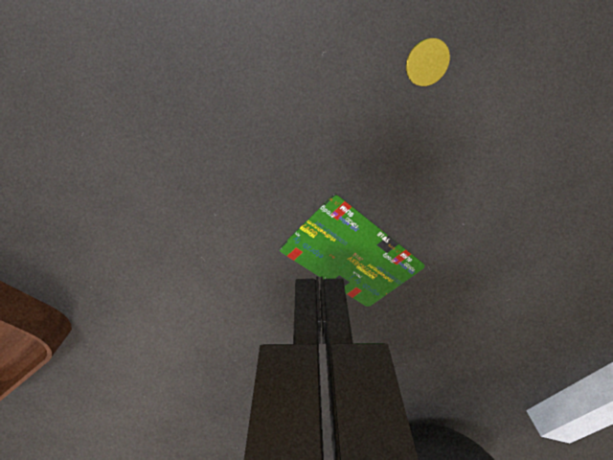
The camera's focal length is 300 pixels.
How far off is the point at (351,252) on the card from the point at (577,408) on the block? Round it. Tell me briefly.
About 11 inches.
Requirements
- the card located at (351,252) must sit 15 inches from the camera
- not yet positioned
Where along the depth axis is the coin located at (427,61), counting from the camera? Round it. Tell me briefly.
Approximately 5 inches.
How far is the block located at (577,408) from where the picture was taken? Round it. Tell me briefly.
Roughly 11 inches from the viewpoint.
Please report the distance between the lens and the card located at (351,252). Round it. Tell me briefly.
Roughly 8 inches from the viewpoint.
